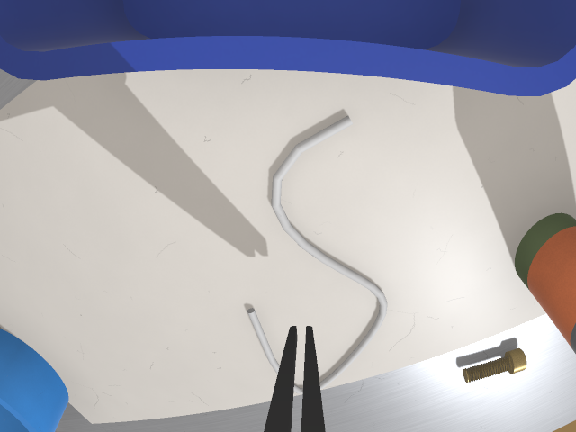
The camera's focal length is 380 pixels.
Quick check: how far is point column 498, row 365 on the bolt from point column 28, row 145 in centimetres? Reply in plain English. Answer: From point column 498, row 365 on the bolt to point column 28, row 145 it is 28.8 centimeters.
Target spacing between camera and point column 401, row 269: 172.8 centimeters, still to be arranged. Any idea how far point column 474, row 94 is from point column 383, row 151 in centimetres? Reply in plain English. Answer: Between point column 474, row 94 and point column 383, row 151, the distance is 4.6 centimeters.
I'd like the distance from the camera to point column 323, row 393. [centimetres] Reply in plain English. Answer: The scene depth at point column 323, row 393 is 22 centimeters.
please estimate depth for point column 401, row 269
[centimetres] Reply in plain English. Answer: The camera sees point column 401, row 269 at a depth of 17.5 centimeters.
